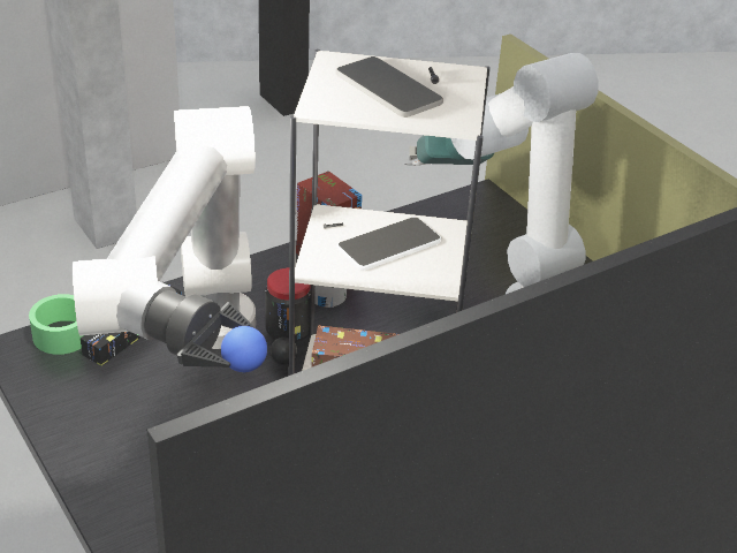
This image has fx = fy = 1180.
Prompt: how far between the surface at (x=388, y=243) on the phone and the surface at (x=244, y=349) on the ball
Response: 361 mm

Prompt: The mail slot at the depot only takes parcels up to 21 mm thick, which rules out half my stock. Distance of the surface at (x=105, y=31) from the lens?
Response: 3121 mm

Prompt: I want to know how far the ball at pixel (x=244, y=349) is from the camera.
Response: 1421 mm

